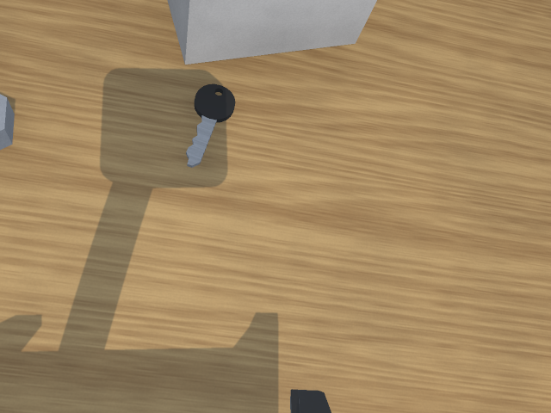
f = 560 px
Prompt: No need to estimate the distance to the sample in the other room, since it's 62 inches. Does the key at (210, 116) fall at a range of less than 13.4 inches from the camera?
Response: Yes

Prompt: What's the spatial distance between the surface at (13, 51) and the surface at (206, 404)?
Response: ~7 inches

